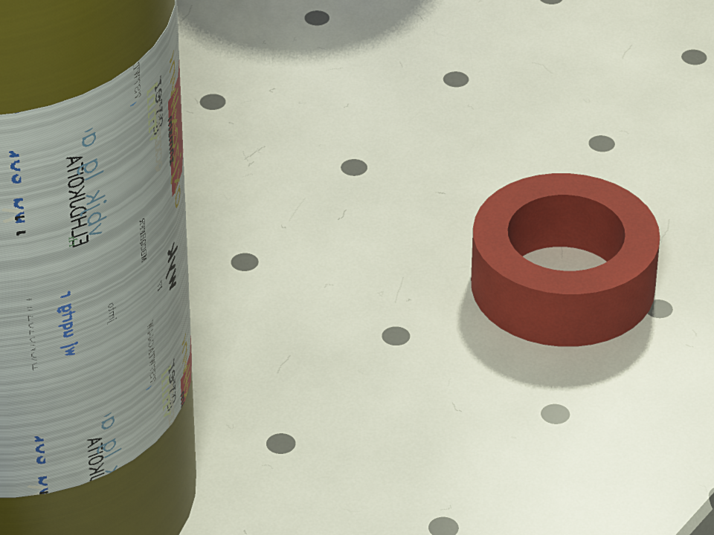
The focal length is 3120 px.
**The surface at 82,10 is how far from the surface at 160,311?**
about 10 centimeters

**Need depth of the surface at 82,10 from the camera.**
about 66 centimeters

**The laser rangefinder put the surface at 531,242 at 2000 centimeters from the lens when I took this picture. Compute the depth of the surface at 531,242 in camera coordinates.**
2000 centimeters can't be right. It looks like about 87 centimeters.

